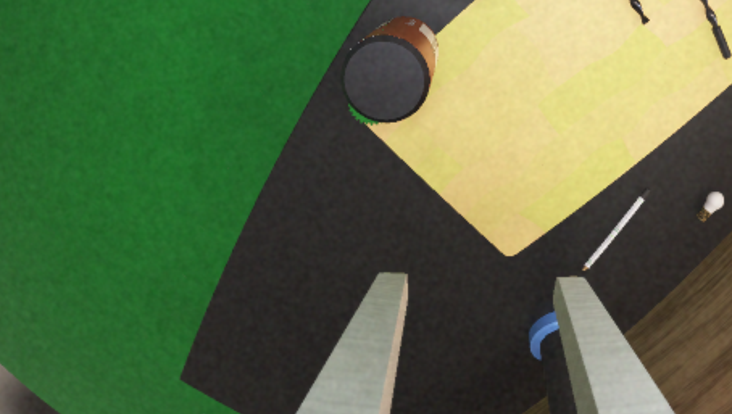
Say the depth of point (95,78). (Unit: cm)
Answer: 143.1
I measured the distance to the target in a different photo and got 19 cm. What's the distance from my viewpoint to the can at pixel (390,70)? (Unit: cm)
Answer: 30.9
